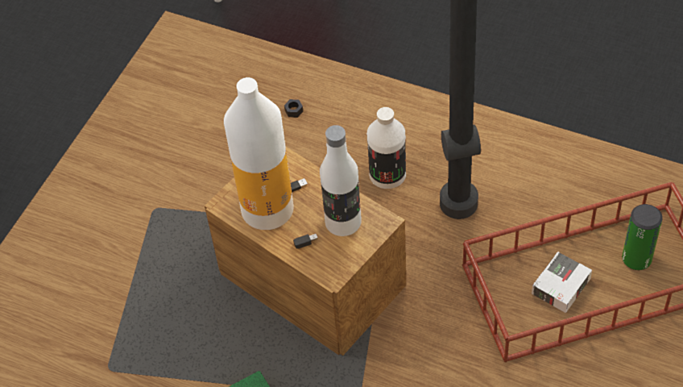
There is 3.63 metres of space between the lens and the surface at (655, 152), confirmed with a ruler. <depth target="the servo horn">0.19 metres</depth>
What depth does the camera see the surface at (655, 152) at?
3.63 metres
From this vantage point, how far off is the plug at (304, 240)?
2.13 metres
